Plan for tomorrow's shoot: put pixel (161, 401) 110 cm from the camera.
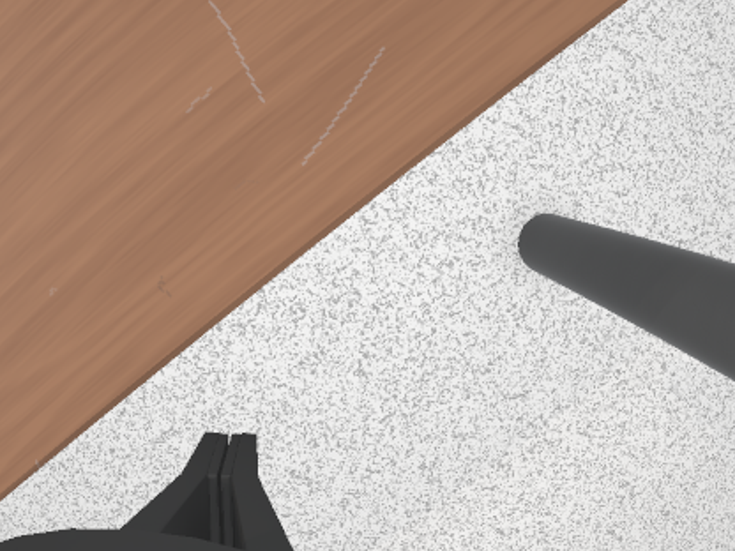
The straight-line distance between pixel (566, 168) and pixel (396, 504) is 58.5 cm.
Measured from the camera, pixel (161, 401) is 94.2 cm away.
